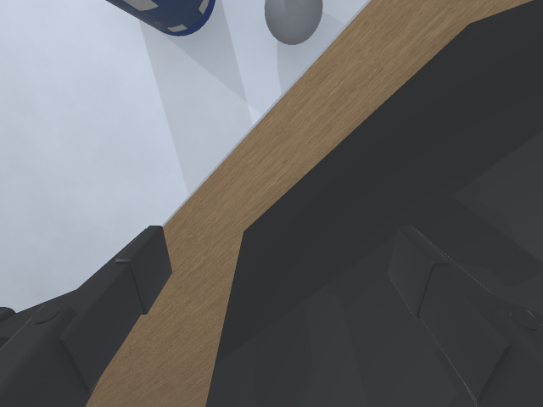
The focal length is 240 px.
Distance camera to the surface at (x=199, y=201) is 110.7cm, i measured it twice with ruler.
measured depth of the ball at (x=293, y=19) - 15.8cm
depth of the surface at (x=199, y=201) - 110.7cm
